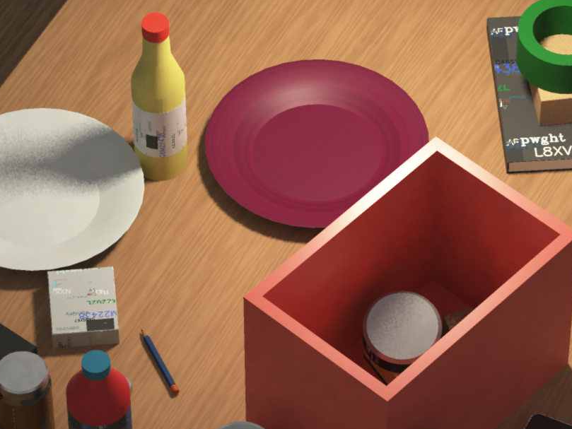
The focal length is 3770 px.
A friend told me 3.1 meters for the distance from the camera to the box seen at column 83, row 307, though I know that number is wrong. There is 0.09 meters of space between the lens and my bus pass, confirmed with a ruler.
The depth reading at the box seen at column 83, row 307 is 4.13 meters.
